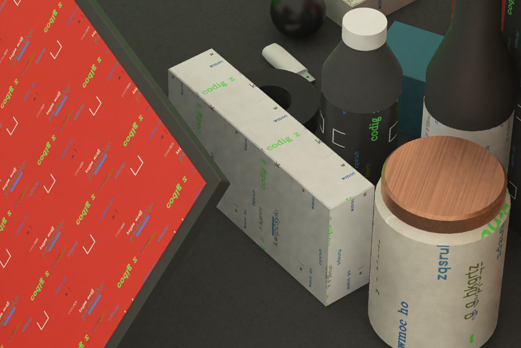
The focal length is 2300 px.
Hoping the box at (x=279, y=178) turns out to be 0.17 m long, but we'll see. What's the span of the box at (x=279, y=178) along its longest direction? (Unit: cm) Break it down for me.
Distance from the camera ≈ 156.4 cm
Edges: (168, 80), (369, 263)
Apparent size = √((369 − 168)² + (263 − 80)²) = 272 px
True size = distance from the camera × apparent size ÷ focal length = 156.4 × 272 ÷ 2300 = 18.5 cm
